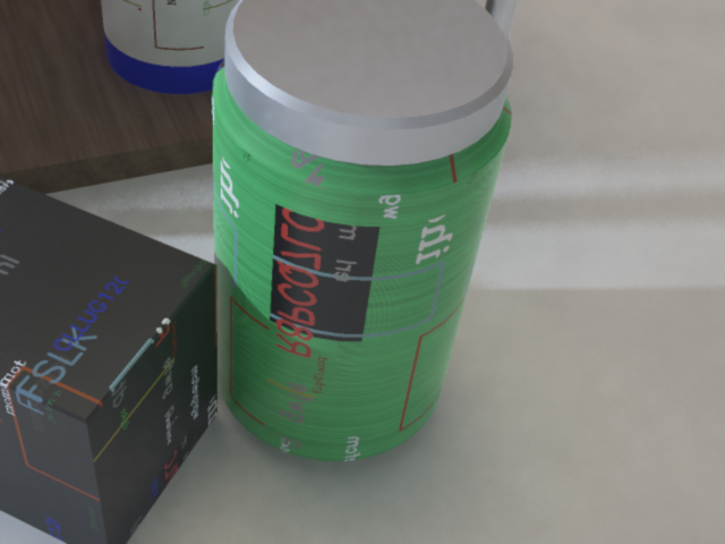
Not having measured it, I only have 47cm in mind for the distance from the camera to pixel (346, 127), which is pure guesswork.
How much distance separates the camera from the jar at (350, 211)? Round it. approx. 25cm
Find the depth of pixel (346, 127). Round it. approx. 23cm
